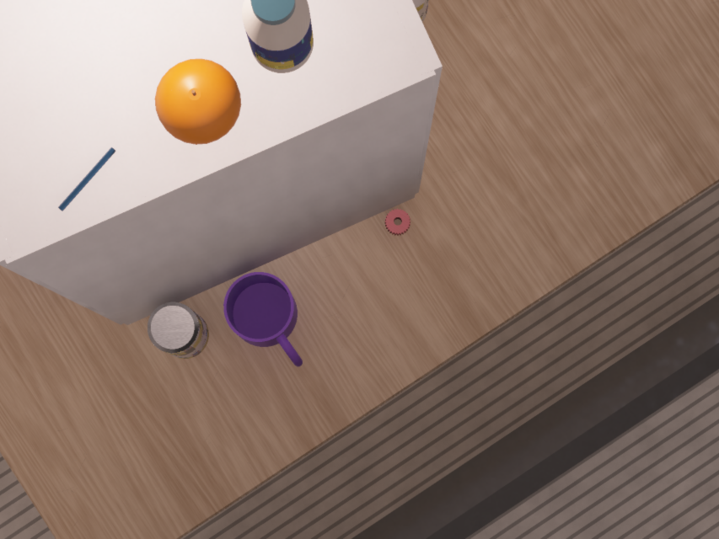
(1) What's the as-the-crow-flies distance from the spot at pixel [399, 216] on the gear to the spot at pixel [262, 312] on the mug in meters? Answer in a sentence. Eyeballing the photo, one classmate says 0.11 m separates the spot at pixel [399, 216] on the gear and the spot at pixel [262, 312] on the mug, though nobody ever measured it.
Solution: From the spot at pixel [399, 216] on the gear to the spot at pixel [262, 312] on the mug it is 0.18 m.
